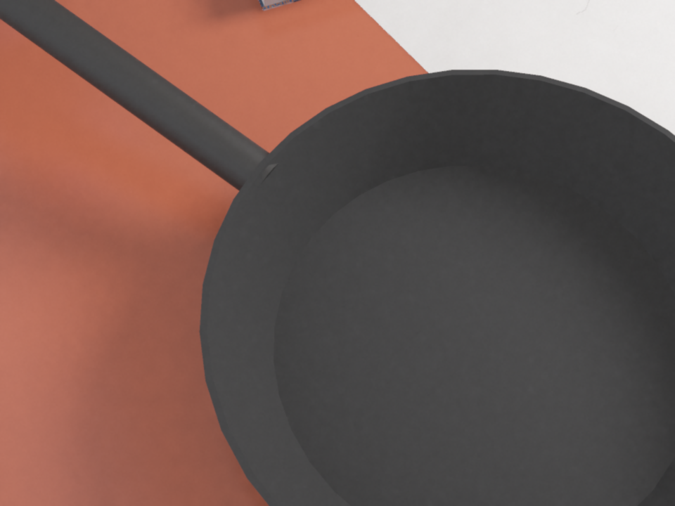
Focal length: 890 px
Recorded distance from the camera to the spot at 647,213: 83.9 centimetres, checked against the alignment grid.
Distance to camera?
The depth is 83.9 centimetres.
